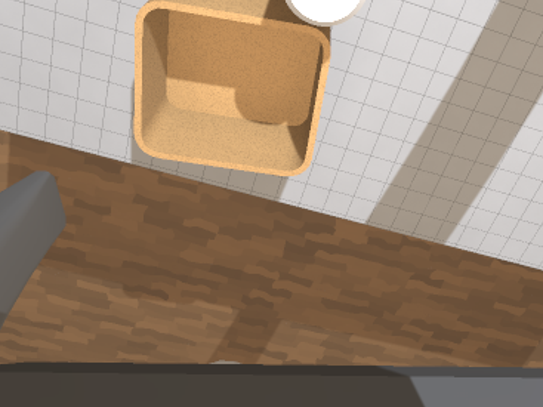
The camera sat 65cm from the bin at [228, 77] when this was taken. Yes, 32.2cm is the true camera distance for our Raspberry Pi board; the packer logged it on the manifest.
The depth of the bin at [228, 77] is 65cm.
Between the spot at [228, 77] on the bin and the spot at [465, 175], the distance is 31.7cm.
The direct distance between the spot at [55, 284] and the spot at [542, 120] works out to 221cm.
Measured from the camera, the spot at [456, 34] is 60cm away.
